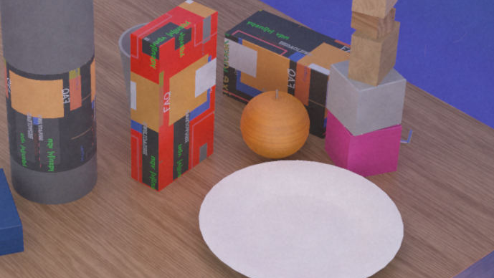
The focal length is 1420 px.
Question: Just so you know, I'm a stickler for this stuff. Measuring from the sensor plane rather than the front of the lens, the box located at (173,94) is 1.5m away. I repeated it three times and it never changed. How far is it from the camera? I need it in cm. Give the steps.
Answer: Depth = 150.0 cm (your figure)
So the depth is 150.0 cm.
